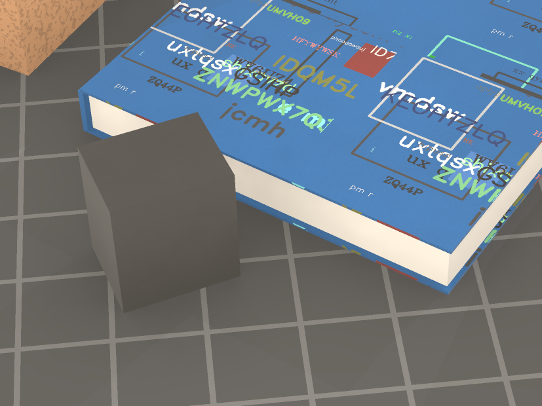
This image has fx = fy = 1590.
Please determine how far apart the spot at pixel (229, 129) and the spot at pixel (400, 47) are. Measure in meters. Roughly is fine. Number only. 0.07
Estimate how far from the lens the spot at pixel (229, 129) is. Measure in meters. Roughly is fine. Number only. 0.49
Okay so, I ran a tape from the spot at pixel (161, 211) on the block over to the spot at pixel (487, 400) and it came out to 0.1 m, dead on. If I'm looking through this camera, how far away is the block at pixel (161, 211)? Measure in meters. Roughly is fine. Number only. 0.43
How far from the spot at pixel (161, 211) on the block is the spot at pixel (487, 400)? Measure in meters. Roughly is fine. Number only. 0.1
